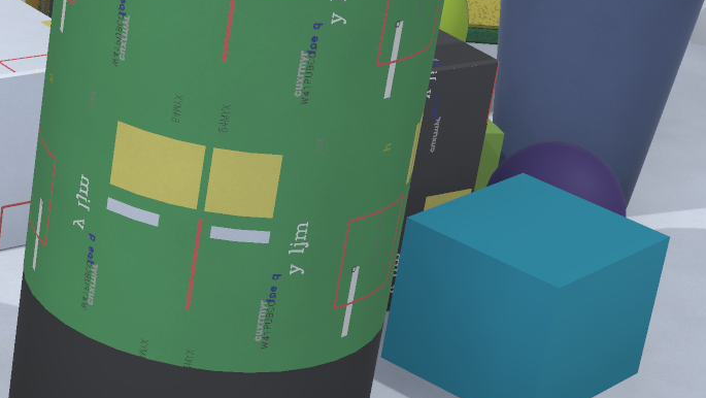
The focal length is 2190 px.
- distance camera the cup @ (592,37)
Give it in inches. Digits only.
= 26.5
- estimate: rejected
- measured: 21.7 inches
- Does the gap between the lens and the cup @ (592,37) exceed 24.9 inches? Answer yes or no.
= no
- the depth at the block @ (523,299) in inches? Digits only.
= 18.1
